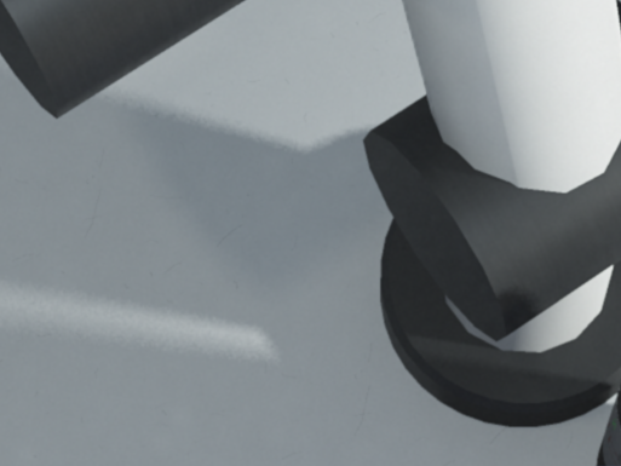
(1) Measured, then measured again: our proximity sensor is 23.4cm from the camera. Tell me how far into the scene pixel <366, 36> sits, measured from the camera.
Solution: Maybe 137.7cm.
